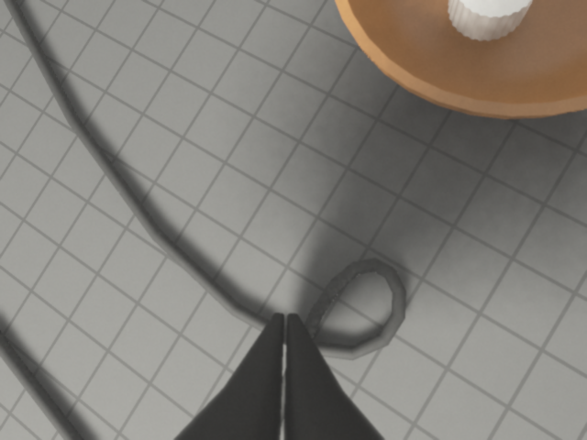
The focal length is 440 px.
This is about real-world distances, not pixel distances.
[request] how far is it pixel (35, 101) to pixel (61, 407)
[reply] 10.9 centimetres
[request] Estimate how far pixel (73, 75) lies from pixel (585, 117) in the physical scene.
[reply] 17.1 centimetres
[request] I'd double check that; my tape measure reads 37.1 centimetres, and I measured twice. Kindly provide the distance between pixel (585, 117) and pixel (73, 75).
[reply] 37.1 centimetres
